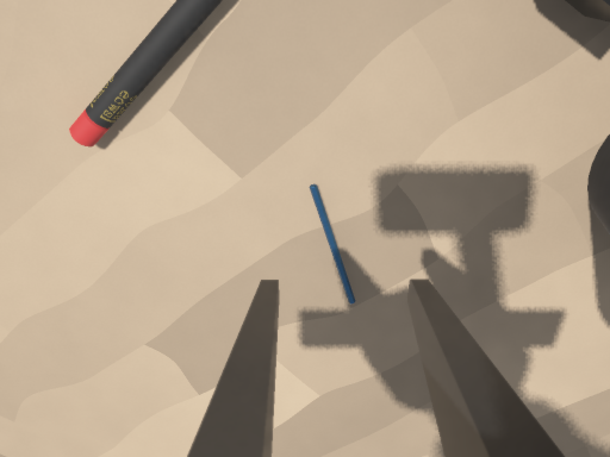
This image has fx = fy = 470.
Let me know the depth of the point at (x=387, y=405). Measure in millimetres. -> approximately 235 mm
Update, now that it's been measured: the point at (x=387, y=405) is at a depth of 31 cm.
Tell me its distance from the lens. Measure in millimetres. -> 310 mm
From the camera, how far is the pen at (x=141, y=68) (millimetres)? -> approximately 189 mm
